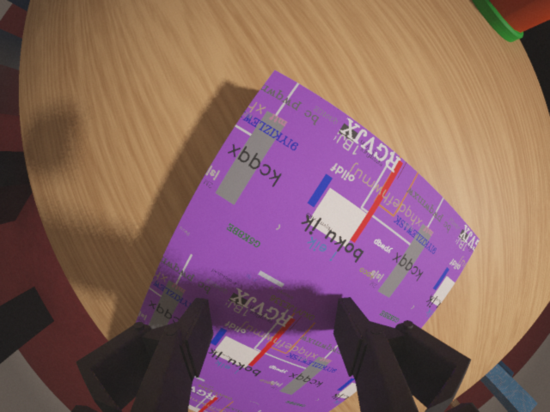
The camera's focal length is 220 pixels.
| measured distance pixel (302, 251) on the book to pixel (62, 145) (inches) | 7.8 |
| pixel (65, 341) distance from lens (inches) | 42.1 |
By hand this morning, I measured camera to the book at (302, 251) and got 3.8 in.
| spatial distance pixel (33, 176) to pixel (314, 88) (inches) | 9.4 |
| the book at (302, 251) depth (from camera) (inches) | 3.8 |
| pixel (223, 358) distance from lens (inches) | 4.2 |
